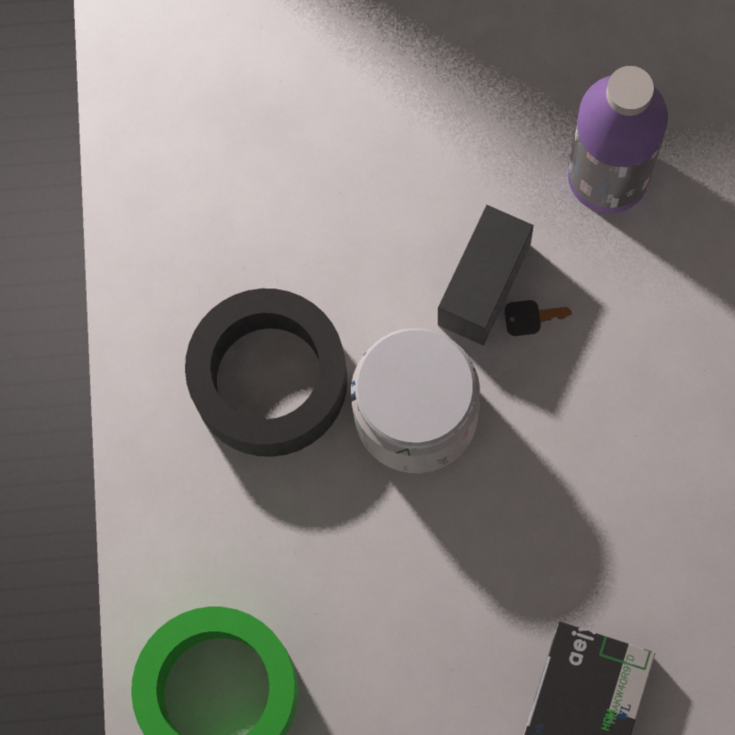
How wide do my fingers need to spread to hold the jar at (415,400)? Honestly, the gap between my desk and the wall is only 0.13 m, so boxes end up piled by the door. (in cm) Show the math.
Distance ≈ 150.4 cm
Opposite edges: (351, 400), (479, 400)
Size in pixels = 479 - 351 = 128 px
Focal length ≈ 2230 px
Real size = distance × size in pixels / focal length = 150.4 × 128 / 2230 = 8.6 cm
